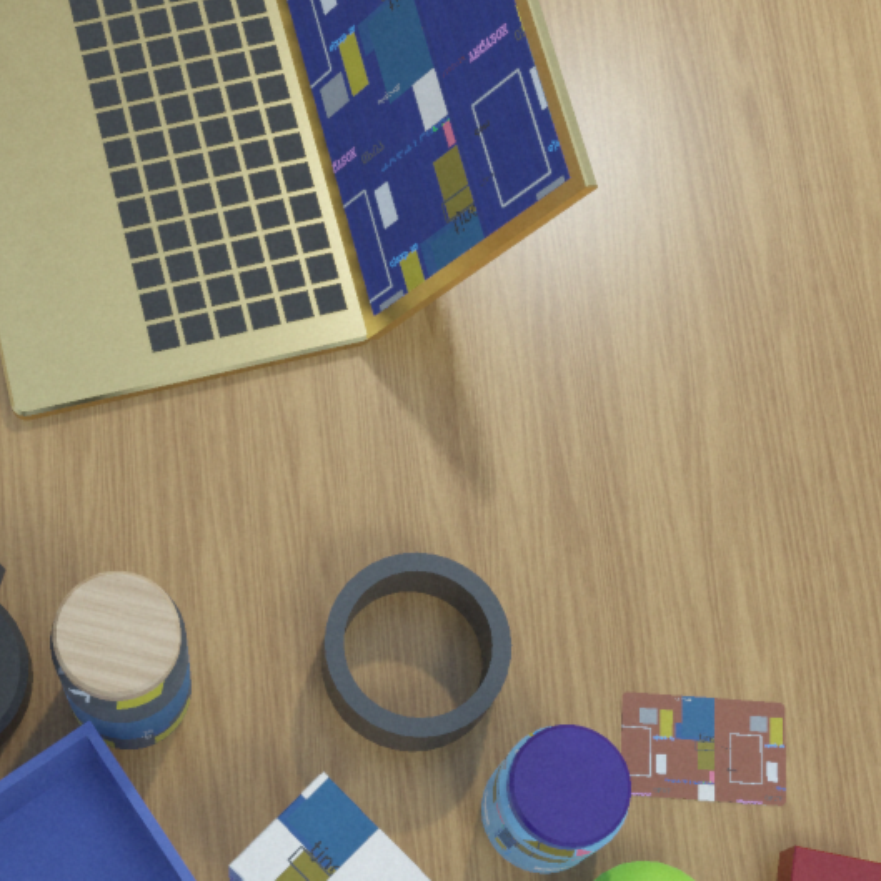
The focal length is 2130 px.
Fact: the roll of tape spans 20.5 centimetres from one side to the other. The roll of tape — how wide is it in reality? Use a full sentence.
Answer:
The width across the roll of tape works out to 20.5 centimetres.
